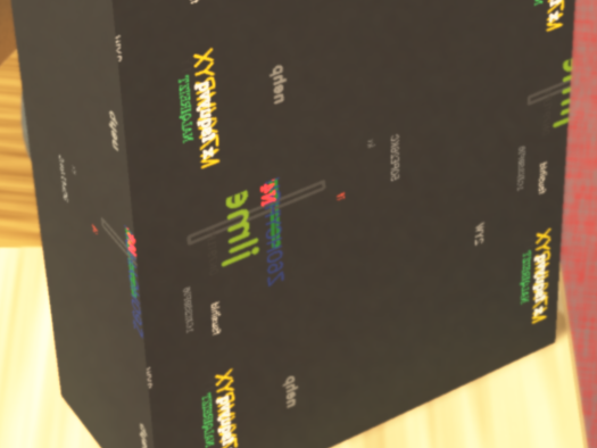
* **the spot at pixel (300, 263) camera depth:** 16.2 inches
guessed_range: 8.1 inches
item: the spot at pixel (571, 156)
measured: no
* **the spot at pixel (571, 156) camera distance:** 76.4 inches
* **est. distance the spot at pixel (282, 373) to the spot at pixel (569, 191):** 58.9 inches
